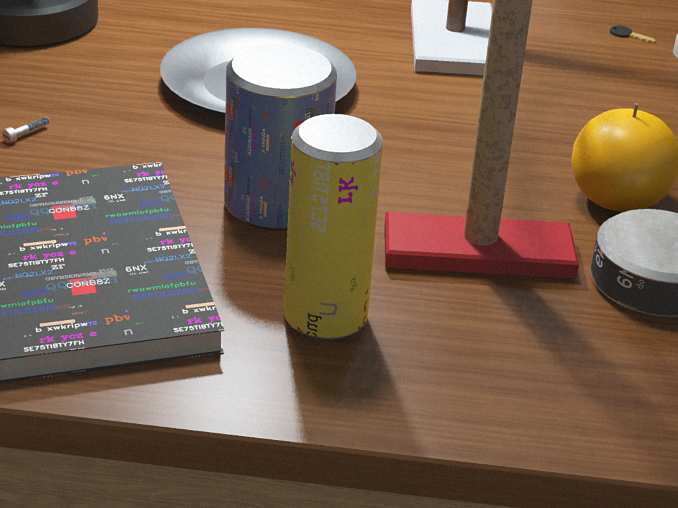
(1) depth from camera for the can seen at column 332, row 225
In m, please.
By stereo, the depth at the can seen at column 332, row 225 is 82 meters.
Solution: I think there's been a mix-up: it looks like 0.816 meters, not 82 meters.
